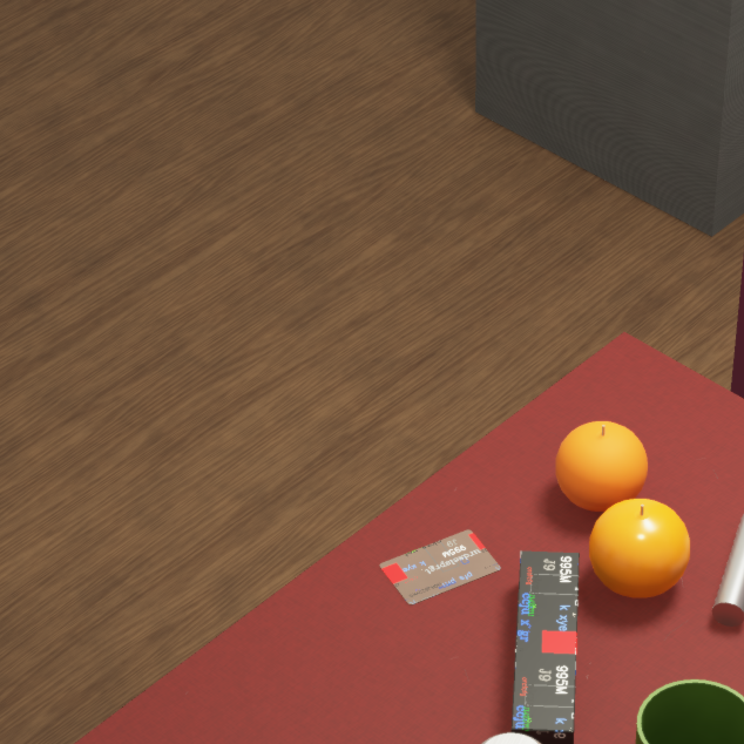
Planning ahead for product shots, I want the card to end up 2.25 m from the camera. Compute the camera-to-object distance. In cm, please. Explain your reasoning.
Physical span ~ 8.4 cm
Edges: (394, 585), (484, 549)
Apparent span = sqrt((484 - 394)**2 + (585 - 549)**2) = 97 px
Focal length ~ 2710 px
Depth = focal length * physical span / apparent span = 2710 * 8.4 / 97 = 234.7 cm
